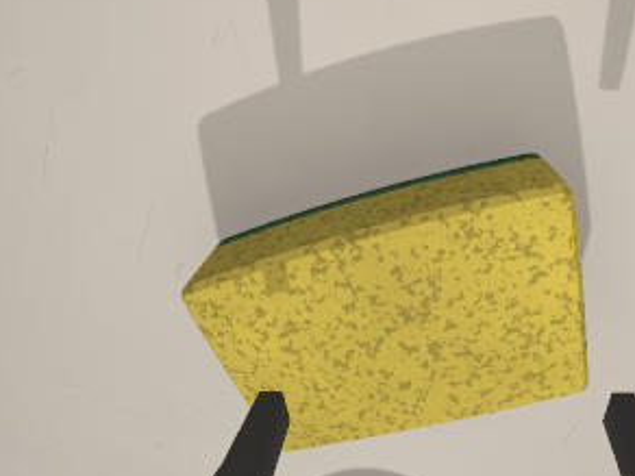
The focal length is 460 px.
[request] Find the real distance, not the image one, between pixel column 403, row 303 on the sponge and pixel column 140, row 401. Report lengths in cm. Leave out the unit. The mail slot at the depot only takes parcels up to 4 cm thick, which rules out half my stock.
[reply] 15.5
